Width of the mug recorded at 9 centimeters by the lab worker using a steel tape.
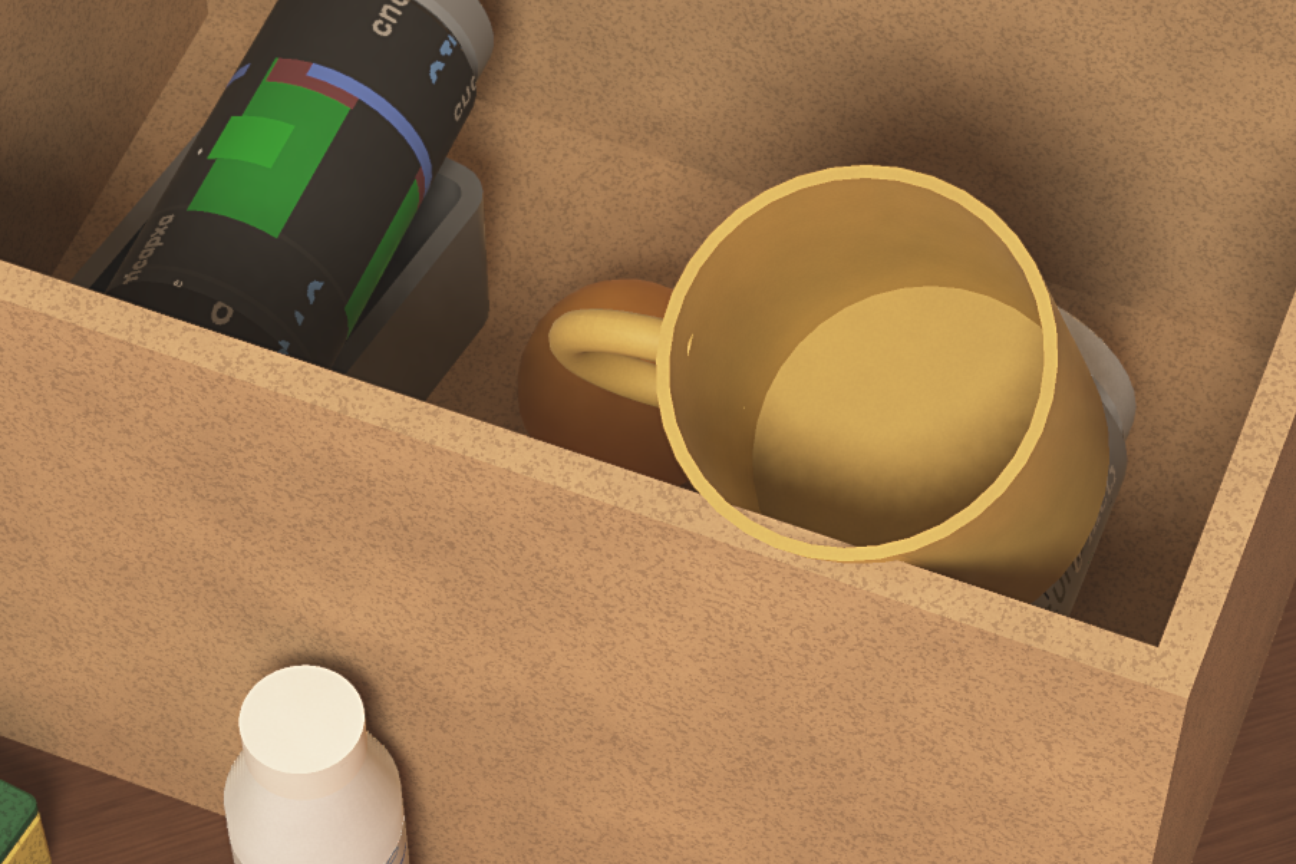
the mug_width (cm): 9
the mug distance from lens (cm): 101
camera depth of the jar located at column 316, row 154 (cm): 109
